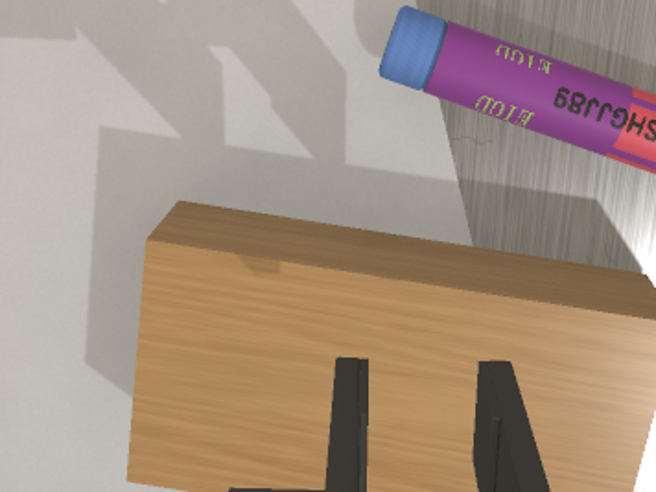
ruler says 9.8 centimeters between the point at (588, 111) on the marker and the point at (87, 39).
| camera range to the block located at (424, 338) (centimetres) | 18 |
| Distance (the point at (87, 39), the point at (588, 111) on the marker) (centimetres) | 9.8 |
